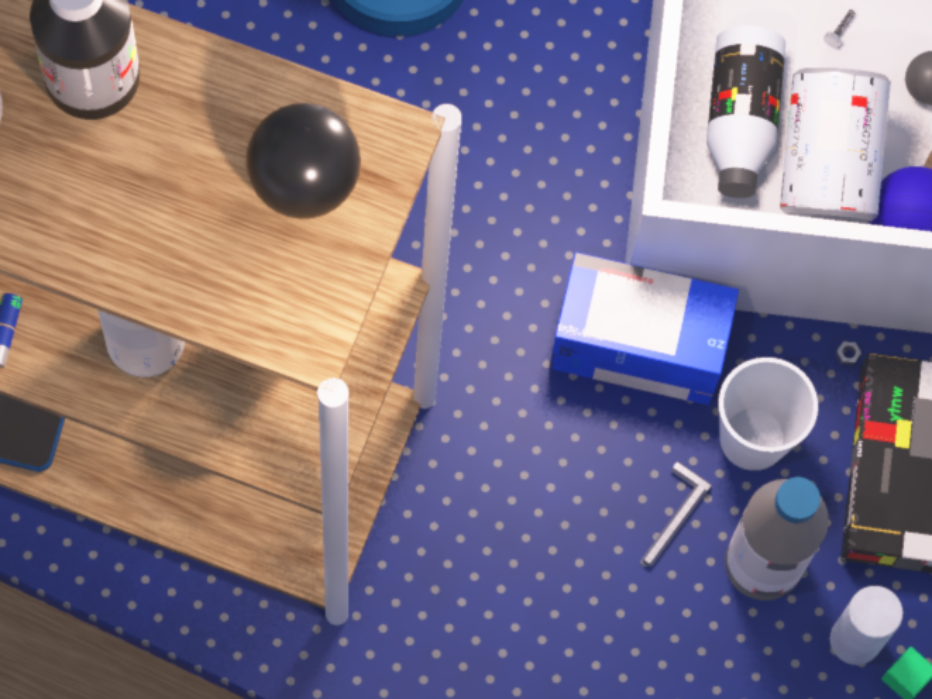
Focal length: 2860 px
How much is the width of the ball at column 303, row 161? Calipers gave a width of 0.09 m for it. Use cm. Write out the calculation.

True span ≈ 9.0 cm (your figure)
There's nothing to calculate: the width is 9.0 cm.
